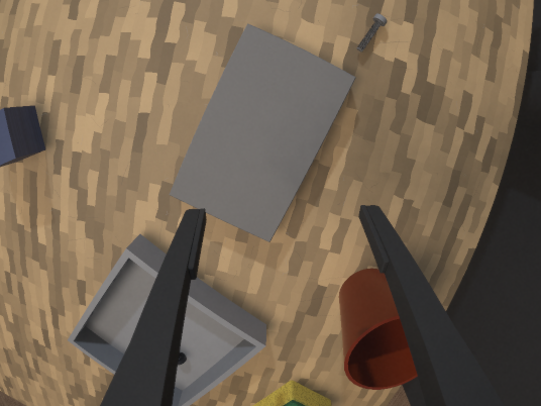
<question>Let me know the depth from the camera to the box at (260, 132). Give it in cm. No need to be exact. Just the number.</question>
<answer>24</answer>
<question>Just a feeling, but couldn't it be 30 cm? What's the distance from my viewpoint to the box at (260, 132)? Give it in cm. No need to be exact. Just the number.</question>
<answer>24</answer>
